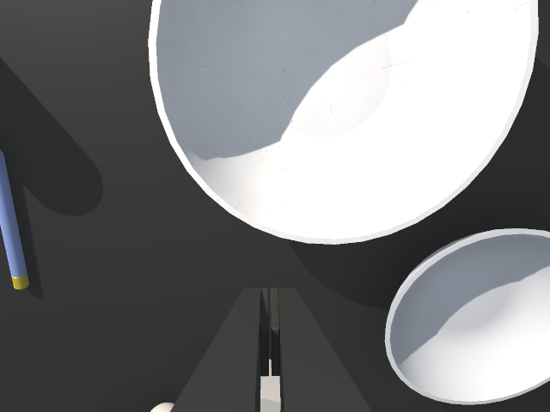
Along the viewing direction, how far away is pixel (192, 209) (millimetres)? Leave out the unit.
210
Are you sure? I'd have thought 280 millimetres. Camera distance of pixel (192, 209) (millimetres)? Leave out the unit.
210
